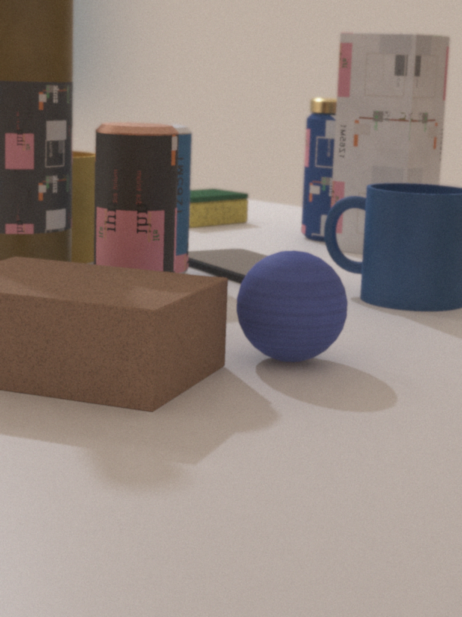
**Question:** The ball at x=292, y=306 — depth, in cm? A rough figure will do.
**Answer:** 68

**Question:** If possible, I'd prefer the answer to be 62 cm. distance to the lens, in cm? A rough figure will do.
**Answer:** 68

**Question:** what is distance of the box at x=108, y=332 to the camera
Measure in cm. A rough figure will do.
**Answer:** 61

